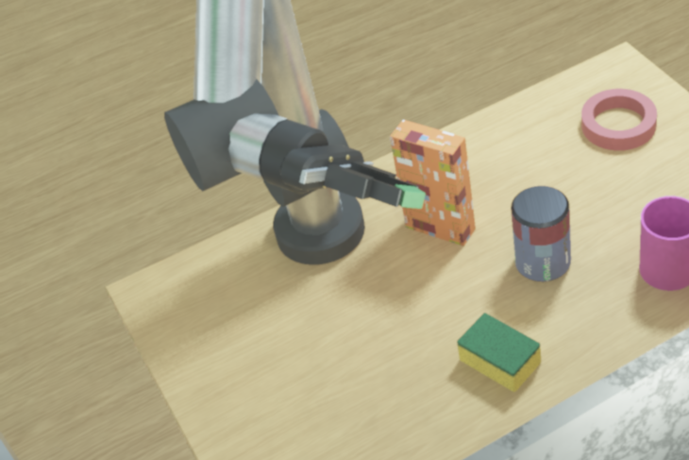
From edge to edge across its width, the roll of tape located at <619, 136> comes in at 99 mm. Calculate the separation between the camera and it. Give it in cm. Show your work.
True size ~ 9.9 cm (given)
Edge pixels: (581, 119), (656, 119)
Apparent size = 656 - 581 = 75 px
Focal length ~ 1180 px
Depth = focal length * true size / apparent size = 1180 * 9.9 / 75 = 155.8 cm
